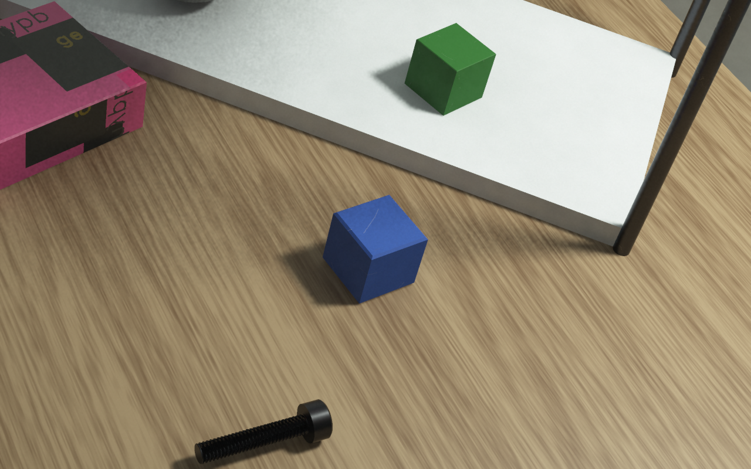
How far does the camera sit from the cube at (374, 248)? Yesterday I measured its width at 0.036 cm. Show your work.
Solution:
0.036 cm can't be right, so I'll go by the picture.
True span: about 3.9 cm
Edge pixels: (338, 276), (409, 219)
Apparent span = sqrt((409 - 338)^2 + (276 - 219)^2) = 91 px
Focal length: about 1290 px
Depth = focal length * true span / apparent span = 1290 * 3.9 / 91 = 55.3 cm
